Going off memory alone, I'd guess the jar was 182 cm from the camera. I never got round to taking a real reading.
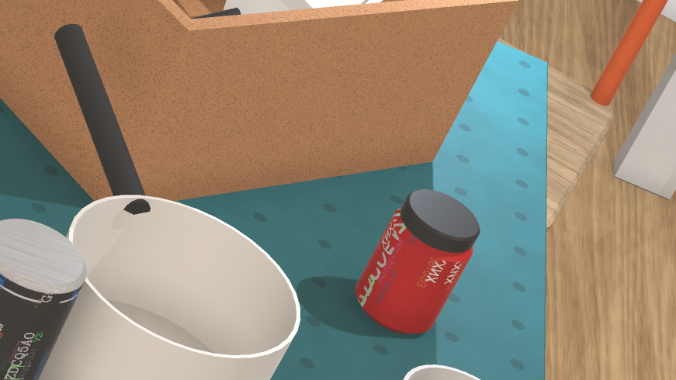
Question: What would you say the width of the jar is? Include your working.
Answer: Depth: about 205.3 cm
Edges: (379, 241), (455, 282)
Size in pixels = sqrt((455 - 379)^2 + (282 - 241)^2) = 86 px
Focal length: about 2720 px
Real size = depth * size in pixels / focal length = 205.3 * 86 / 2720 = 6.5 cm
